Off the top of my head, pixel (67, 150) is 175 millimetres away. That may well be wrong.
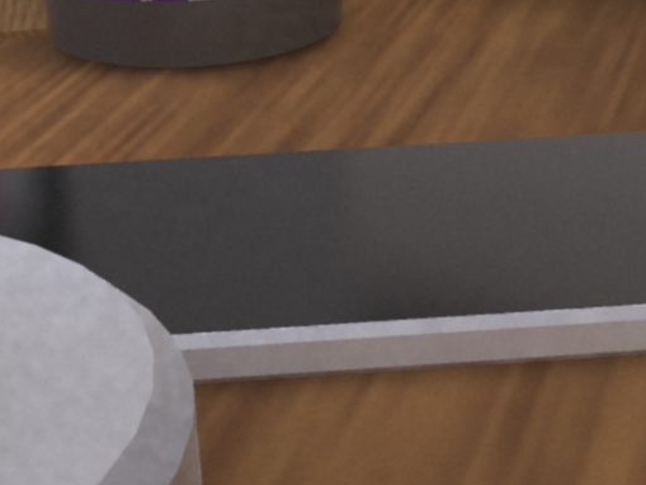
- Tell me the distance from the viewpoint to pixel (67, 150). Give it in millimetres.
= 359
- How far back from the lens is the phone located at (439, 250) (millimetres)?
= 286
